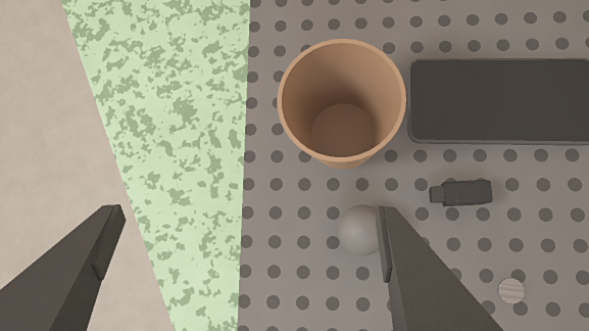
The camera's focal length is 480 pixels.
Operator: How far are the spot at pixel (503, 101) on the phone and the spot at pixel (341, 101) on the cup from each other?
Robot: about 134 mm
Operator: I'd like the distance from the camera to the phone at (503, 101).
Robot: about 392 mm
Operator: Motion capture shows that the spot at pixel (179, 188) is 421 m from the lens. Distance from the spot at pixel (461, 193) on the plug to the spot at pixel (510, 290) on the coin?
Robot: about 84 mm
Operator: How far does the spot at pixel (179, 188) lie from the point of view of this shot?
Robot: That 421 m doesn't fit this picture. I'd estimate 421 mm.
